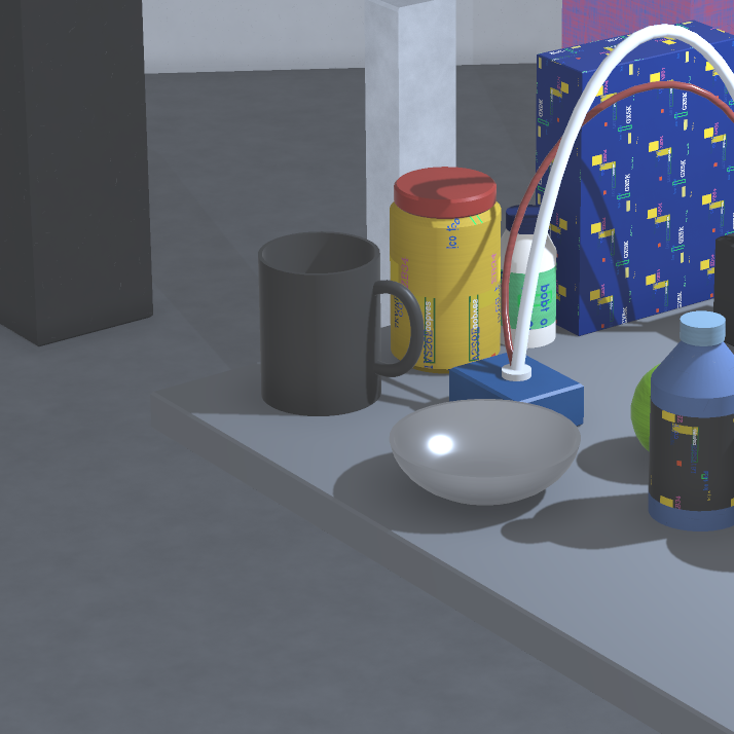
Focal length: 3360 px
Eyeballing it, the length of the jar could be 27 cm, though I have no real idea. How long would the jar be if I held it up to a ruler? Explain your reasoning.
Depth: about 247.8 cm
Edges: (445, 167), (445, 372)
Size in pixels = 372 - 167 = 205 px
Physical size = depth * size in pixels / focal length = 247.8 * 205 / 3360 = 15.1 cm
